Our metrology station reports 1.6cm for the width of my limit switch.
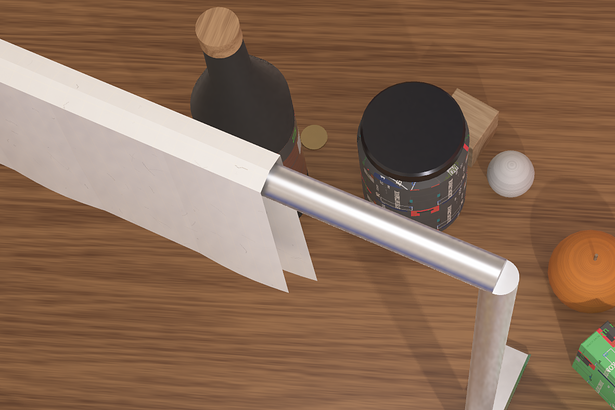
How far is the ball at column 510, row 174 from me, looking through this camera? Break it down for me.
True span ≈ 3.9 cm
Edges: (493, 190), (527, 157)
Span in pixels = √((527 - 493)² + (190 - 157)²) = 47 px
Focal length ≈ 1320 px
Depth = focal length × true span / span in pixels = 1320 × 3.9 / 47 = 109.5 cm
